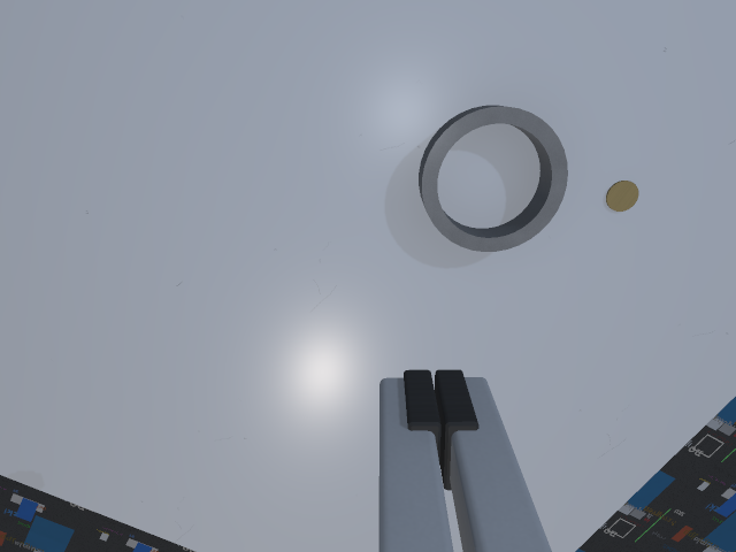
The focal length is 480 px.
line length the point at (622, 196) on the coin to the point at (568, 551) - 14.1 in
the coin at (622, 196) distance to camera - 13.4 in
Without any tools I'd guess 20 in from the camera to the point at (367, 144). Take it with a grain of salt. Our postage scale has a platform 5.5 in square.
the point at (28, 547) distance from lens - 61.3 in
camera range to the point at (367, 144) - 13.1 in
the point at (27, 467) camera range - 17.4 in
